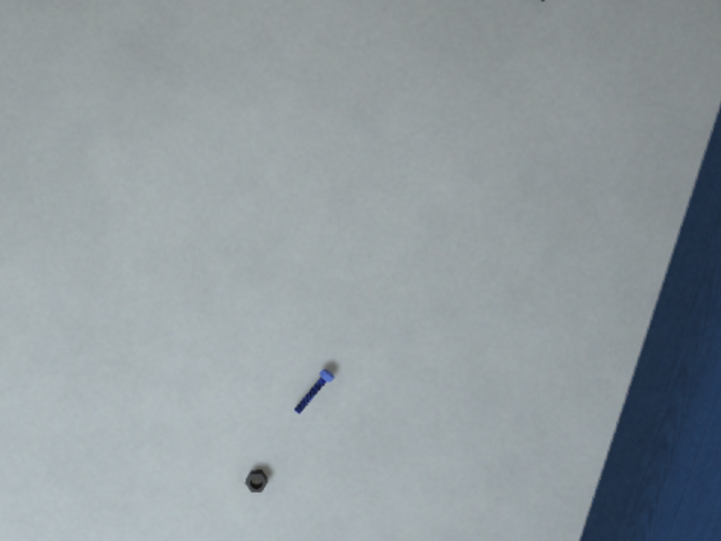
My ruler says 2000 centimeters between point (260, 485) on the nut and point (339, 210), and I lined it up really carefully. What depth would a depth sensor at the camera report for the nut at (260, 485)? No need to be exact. approx. 36 centimeters
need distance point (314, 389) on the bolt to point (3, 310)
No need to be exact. approx. 15 centimeters
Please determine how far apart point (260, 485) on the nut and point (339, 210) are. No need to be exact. Roughly 14 centimeters. The 2000 centimeters figure must have the wrong number or unit.
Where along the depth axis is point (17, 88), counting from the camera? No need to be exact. approx. 32 centimeters
